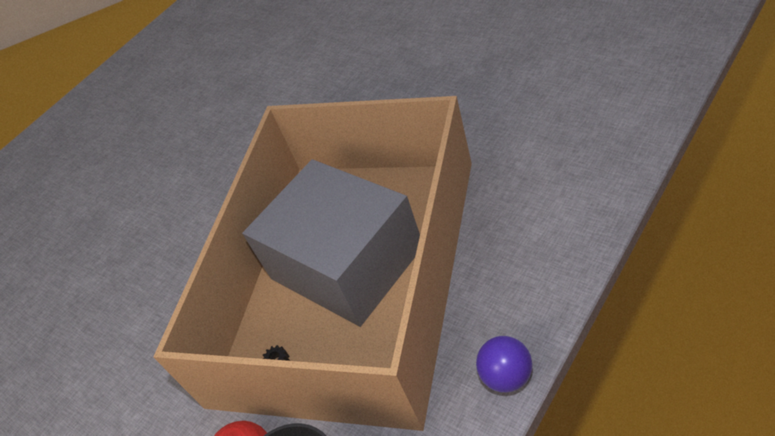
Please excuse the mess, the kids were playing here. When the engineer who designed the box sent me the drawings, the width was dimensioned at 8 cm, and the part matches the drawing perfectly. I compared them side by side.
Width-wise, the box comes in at 8 cm.
